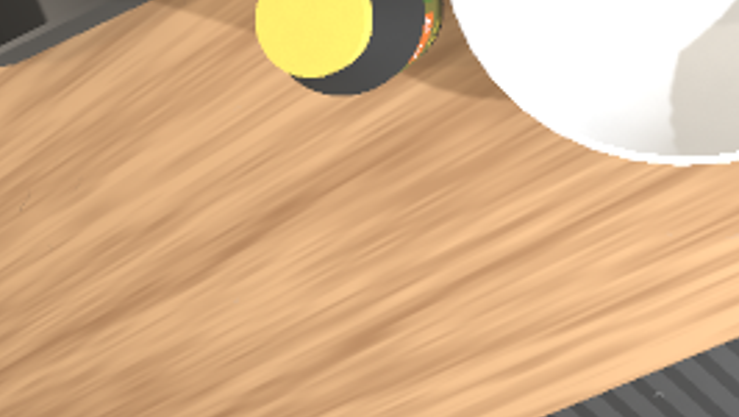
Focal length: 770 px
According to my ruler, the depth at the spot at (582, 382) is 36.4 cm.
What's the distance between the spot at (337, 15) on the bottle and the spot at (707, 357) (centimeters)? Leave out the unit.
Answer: 24.3
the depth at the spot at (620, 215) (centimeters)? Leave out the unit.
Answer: 34.1
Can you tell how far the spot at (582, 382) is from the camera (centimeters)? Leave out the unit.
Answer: 36.4
